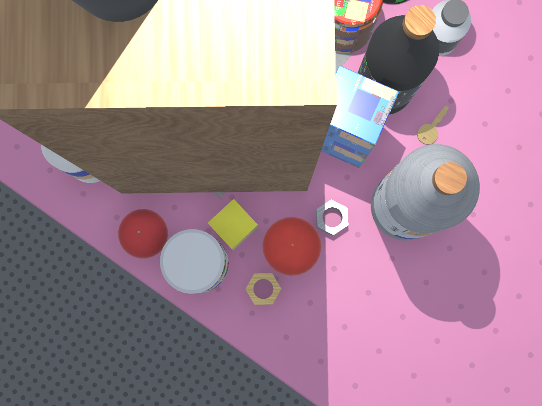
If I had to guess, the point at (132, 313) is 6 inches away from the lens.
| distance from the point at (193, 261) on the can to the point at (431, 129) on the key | 13.9 inches |
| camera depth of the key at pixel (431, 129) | 47.6 inches |
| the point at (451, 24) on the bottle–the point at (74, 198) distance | 20.1 inches |
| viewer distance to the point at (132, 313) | 77.5 inches |
